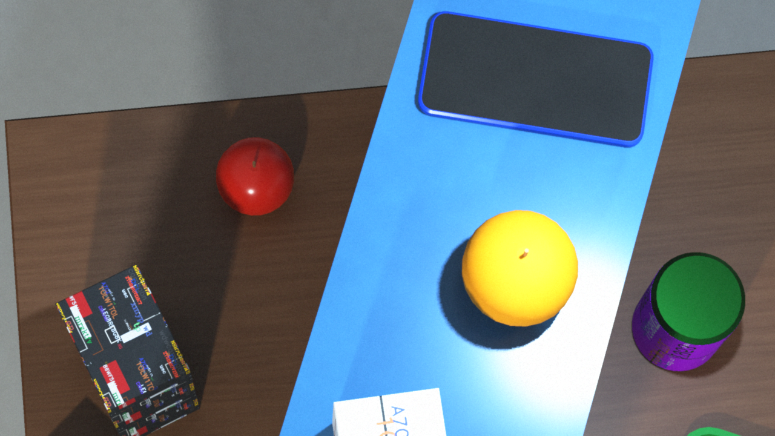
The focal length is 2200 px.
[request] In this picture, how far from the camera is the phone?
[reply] 142 centimetres
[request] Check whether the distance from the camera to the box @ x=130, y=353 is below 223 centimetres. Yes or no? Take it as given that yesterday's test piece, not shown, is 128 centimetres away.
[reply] yes
